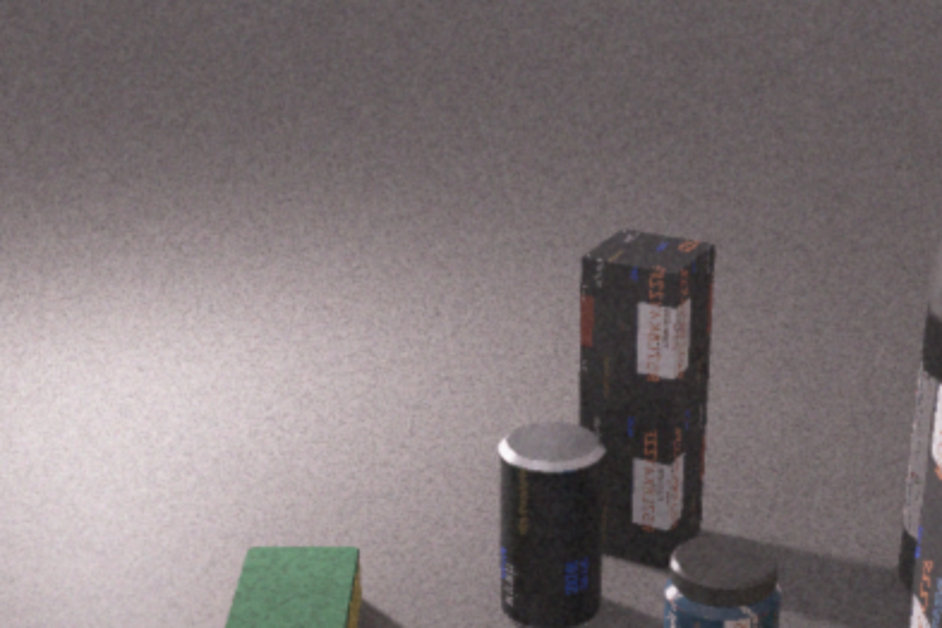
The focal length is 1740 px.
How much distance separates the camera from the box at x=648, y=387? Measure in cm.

about 113.3 centimetres

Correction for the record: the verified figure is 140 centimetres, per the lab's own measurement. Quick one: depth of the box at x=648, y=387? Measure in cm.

140 centimetres

